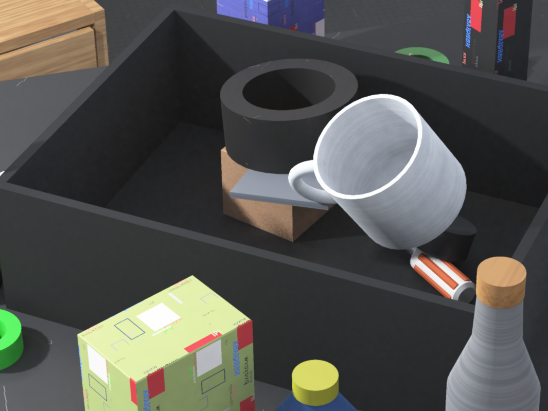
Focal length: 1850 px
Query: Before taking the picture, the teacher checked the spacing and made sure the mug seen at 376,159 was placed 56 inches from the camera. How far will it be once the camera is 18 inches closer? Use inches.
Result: 38 inches.
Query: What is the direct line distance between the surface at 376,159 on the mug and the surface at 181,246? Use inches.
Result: Approximately 7 inches.
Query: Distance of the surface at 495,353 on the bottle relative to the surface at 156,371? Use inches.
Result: Approximately 8.3 inches.
